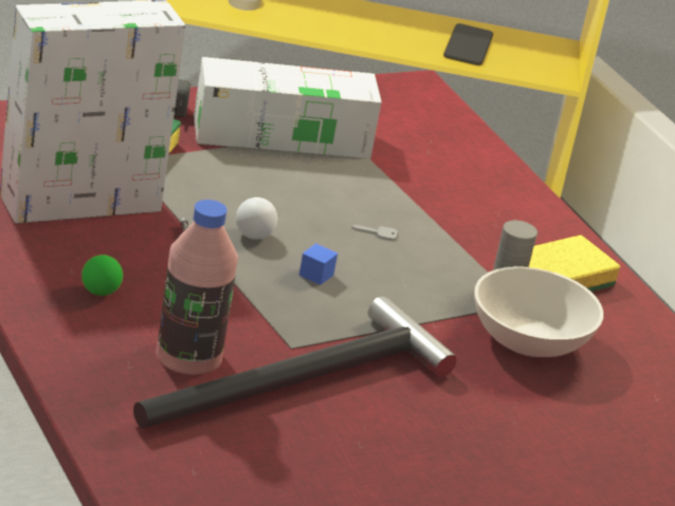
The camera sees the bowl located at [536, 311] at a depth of 2.14 metres.
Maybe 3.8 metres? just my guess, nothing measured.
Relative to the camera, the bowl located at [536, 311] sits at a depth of 2.14 metres.
